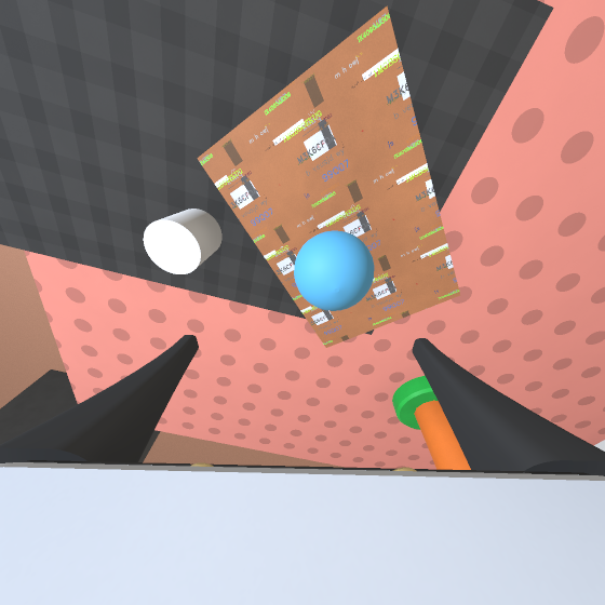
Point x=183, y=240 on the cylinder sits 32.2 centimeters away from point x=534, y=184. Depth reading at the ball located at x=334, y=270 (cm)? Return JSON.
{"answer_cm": 16.2}

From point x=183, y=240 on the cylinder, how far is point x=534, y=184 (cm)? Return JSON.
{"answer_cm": 32.2}

